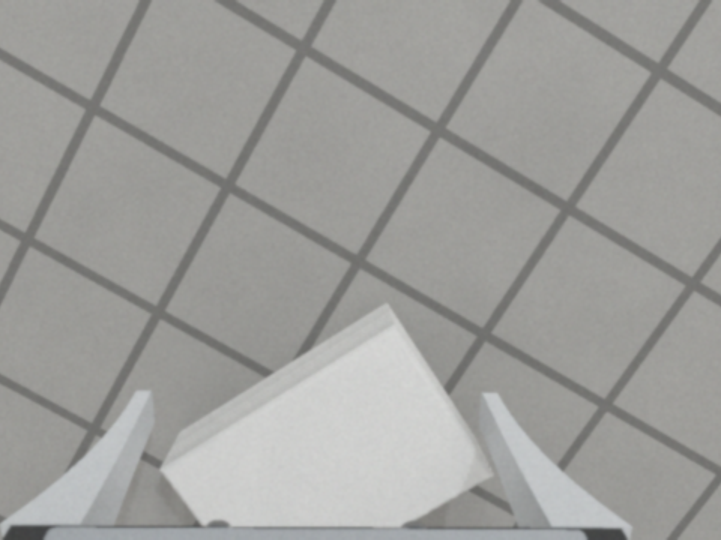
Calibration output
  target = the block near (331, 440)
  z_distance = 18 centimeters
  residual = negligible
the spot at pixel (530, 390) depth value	21 centimeters
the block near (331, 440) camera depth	18 centimeters
